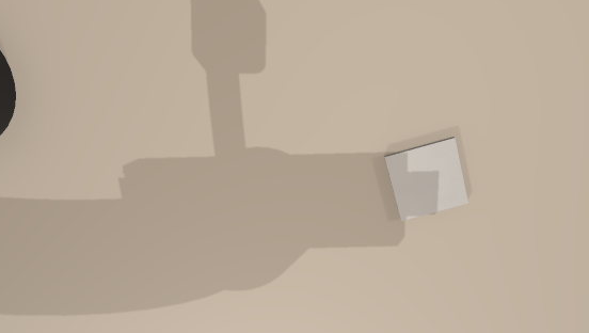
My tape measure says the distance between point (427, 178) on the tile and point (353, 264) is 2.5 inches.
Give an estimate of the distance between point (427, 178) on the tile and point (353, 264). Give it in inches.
2.5 inches
